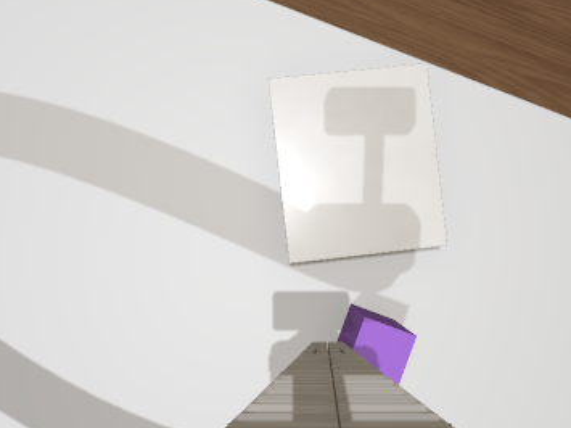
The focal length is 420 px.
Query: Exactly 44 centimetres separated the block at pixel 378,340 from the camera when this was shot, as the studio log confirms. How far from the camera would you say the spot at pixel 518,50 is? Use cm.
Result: 162 centimetres
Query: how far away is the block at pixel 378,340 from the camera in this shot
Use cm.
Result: 44 centimetres
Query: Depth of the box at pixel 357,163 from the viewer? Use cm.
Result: 51 centimetres
